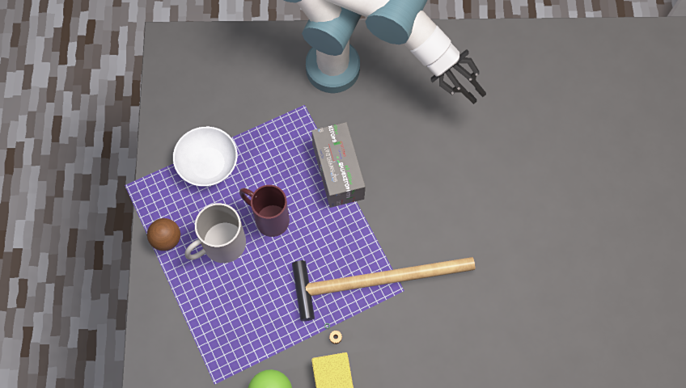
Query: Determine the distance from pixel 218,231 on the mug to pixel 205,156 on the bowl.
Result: Approx. 16 cm
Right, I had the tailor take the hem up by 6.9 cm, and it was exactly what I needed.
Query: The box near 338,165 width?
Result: Approx. 7 cm
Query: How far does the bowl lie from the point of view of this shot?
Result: Approx. 180 cm
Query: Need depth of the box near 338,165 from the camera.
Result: Approx. 172 cm
